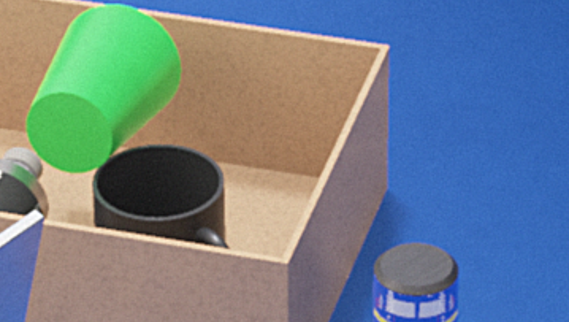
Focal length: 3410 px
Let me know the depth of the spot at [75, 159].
2.26m

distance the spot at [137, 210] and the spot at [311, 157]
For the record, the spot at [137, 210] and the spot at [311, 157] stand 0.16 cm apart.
It looks closer to 0.16m, so I'd double-check that 0.16 cm.

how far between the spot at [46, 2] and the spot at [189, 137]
0.14m

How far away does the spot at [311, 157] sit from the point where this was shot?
2.42m

